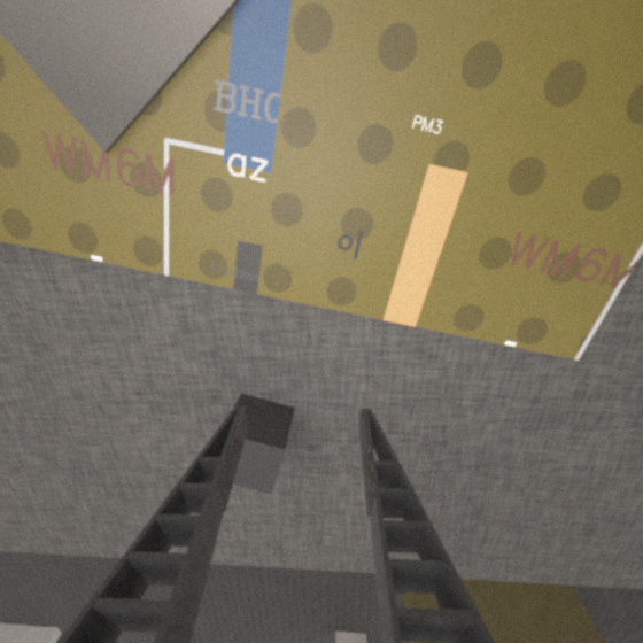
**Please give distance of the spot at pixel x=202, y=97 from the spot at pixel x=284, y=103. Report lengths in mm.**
Roughly 42 millimeters.

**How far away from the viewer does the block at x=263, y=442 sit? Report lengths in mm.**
Roughly 191 millimeters.

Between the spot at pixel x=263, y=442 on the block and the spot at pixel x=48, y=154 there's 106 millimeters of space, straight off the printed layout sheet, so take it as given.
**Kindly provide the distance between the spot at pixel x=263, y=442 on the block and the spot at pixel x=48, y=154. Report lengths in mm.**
106 millimeters.

